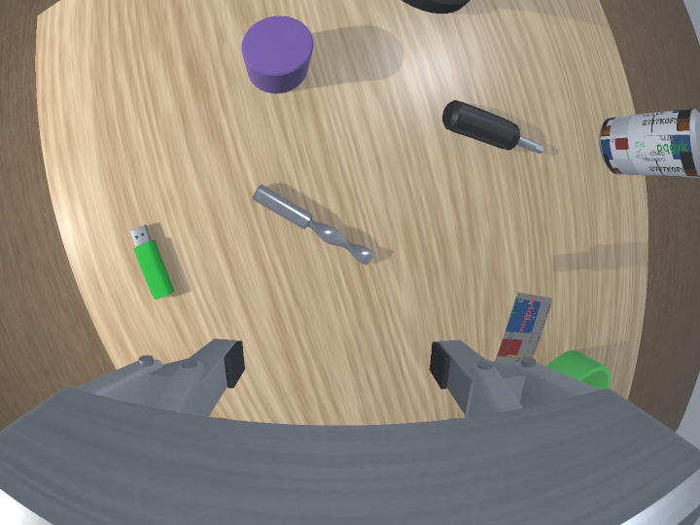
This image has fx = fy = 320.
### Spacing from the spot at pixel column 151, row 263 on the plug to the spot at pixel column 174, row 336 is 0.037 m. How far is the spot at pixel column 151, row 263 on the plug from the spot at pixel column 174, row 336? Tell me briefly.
0.037 m

